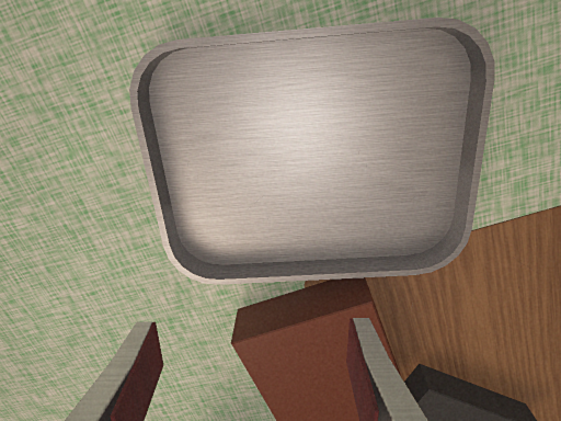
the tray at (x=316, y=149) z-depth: 22 cm
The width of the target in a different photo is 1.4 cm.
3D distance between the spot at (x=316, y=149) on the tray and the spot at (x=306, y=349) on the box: 13 cm
